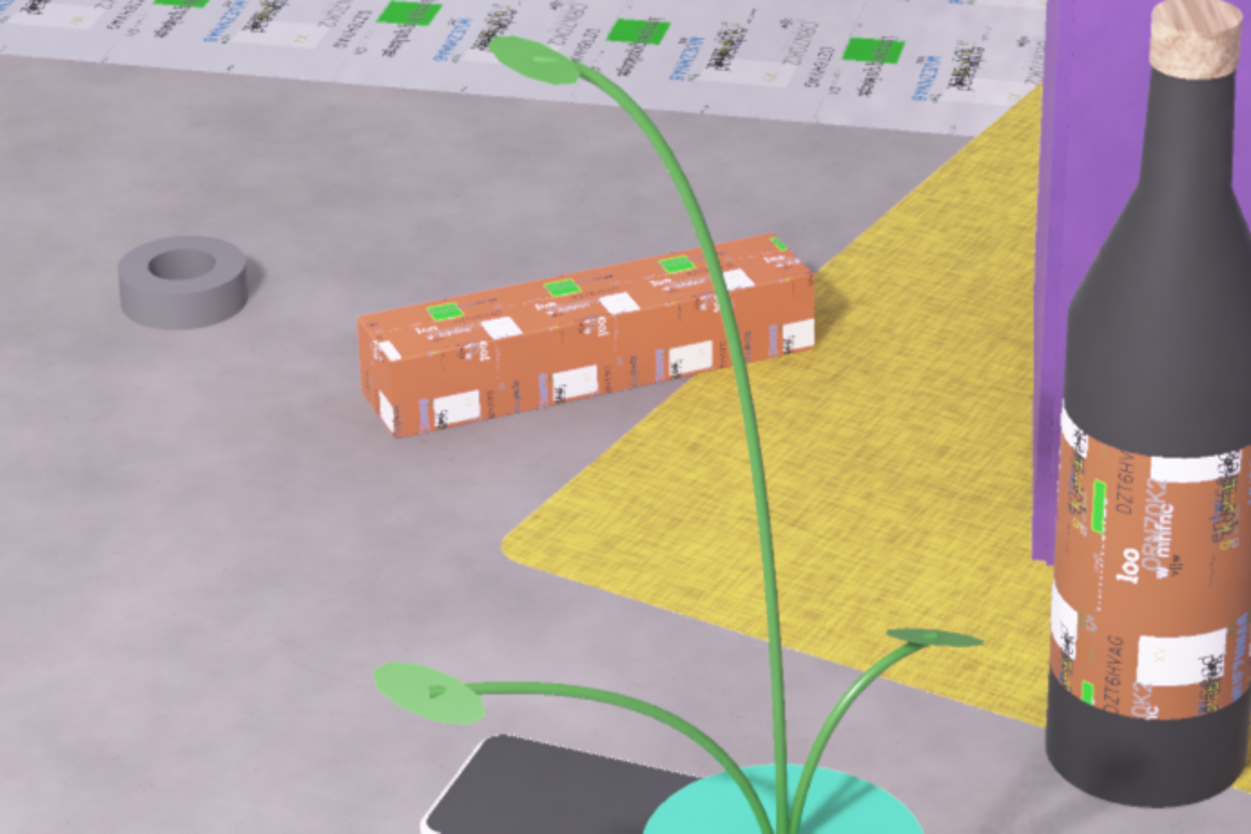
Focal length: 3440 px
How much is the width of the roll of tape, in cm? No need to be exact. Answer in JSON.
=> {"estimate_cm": 6}
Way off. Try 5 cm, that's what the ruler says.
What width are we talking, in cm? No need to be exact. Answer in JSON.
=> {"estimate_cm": 5}
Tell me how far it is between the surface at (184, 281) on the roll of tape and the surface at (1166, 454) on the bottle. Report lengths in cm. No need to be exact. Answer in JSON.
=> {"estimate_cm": 48}
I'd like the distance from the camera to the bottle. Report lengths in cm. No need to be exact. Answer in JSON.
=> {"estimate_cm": 100}
